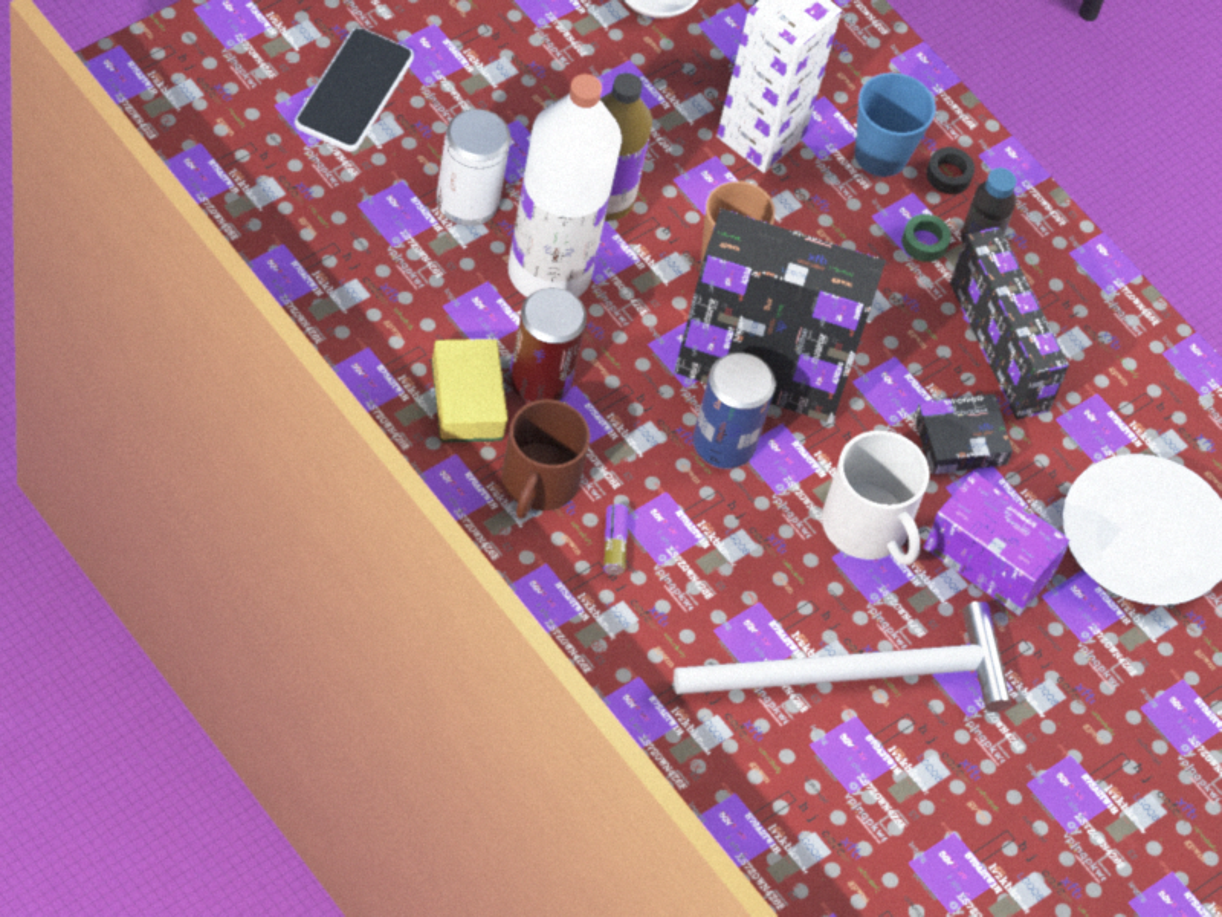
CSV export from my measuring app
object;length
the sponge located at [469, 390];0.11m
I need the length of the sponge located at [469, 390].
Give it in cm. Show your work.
True size ≈ 11.0 cm (as stated)
No estimate is needed, so the answer is 11.0 cm.
